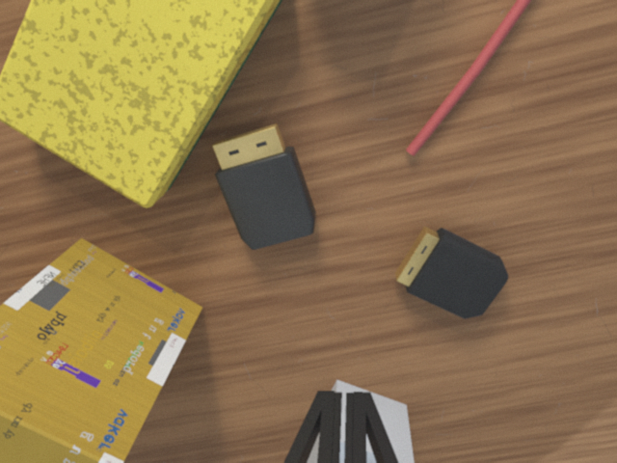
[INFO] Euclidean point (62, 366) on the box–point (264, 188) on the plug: 4 in
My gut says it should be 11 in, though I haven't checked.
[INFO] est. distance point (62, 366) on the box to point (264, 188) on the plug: 4 in
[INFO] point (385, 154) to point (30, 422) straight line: 6 in
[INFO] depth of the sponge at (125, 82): 7 in
